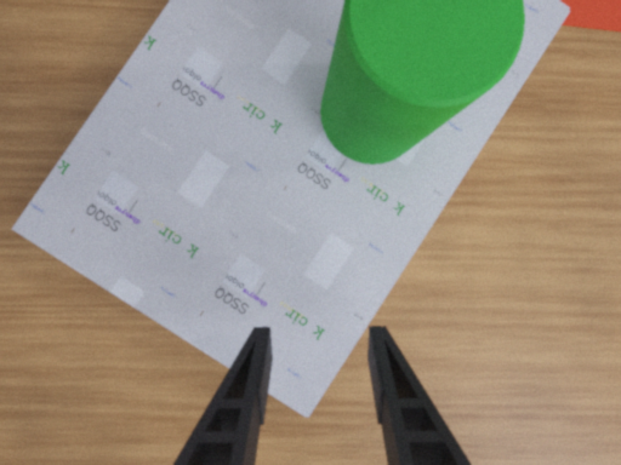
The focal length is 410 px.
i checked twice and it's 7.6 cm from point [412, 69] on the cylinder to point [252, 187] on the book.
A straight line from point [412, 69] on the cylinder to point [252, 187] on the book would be 7.6 cm long.
